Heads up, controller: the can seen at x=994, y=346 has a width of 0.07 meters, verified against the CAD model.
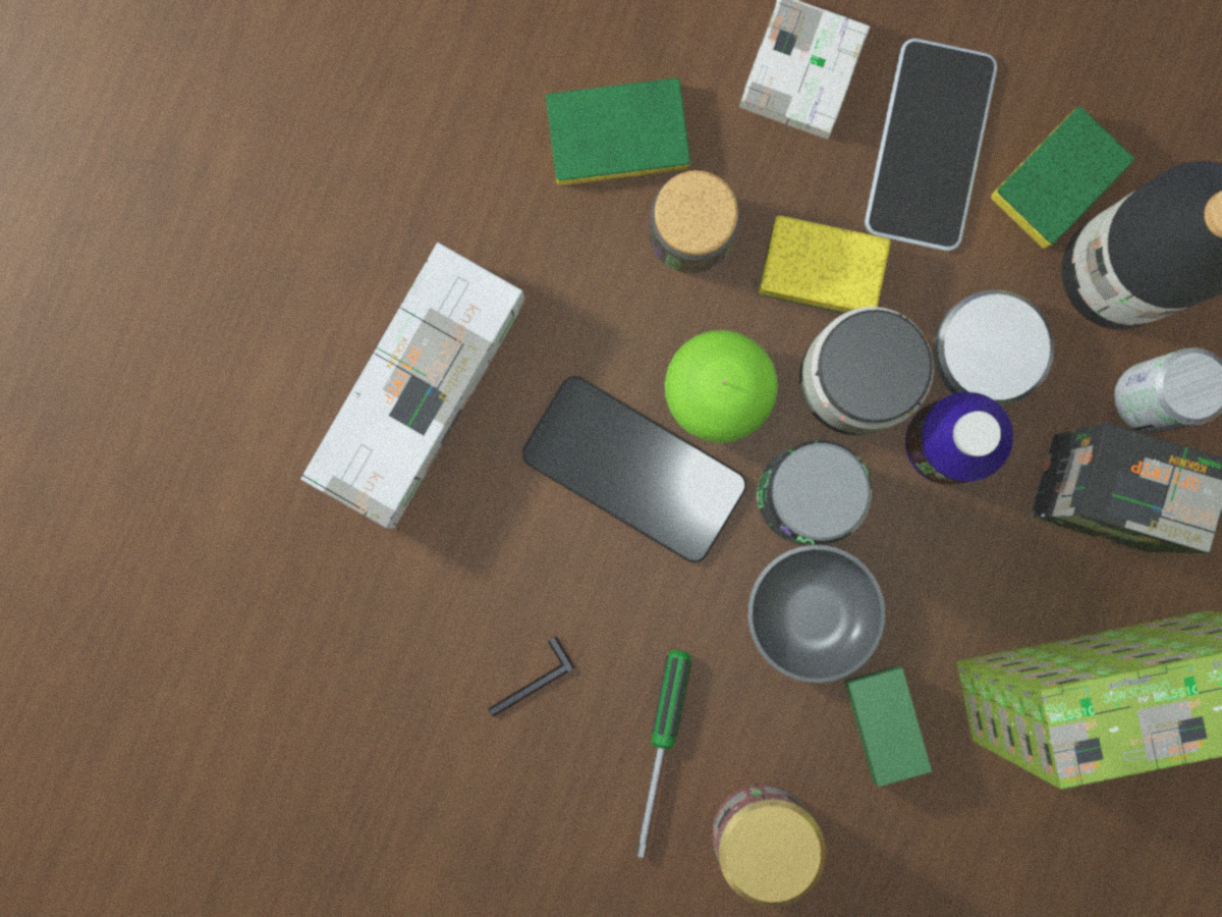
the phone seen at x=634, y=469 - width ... 0.06 meters
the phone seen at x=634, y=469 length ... 0.13 meters
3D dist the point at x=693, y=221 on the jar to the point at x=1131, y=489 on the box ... 0.28 meters
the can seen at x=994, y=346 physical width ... 0.07 meters
